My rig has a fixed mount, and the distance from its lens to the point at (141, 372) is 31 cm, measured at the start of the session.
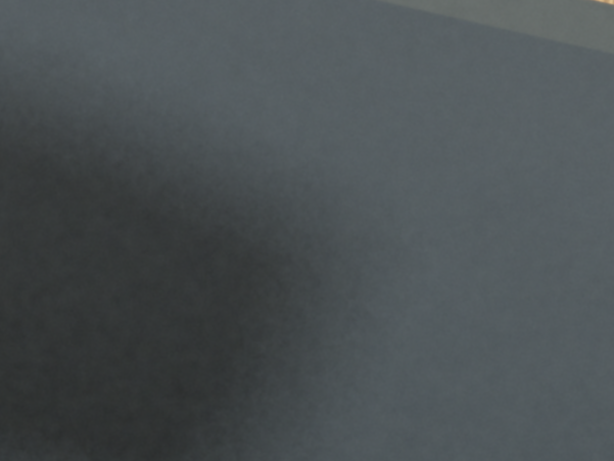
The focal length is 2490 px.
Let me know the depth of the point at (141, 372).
31 cm
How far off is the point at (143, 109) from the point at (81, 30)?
1.3 cm
